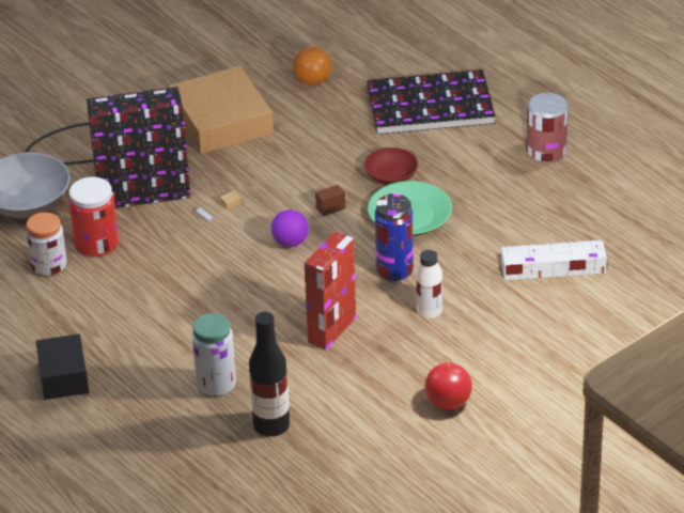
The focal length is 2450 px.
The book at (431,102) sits 4.62 metres from the camera.
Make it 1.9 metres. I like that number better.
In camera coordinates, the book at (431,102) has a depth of 4.62 metres.
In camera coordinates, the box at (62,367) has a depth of 4.03 metres.
